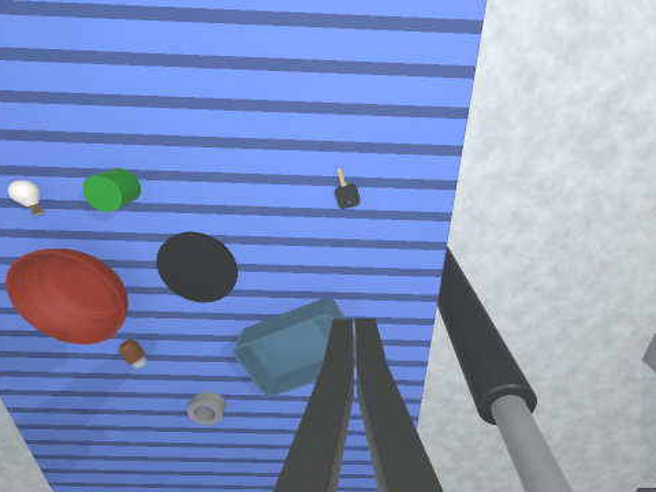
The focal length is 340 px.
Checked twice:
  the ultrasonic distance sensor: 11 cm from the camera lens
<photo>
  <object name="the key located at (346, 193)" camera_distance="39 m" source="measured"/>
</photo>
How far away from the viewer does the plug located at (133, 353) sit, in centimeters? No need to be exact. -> about 50 cm
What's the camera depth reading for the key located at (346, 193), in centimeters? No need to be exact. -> That 39 m doesn't fit this picture. I'd estimate 39 cm.
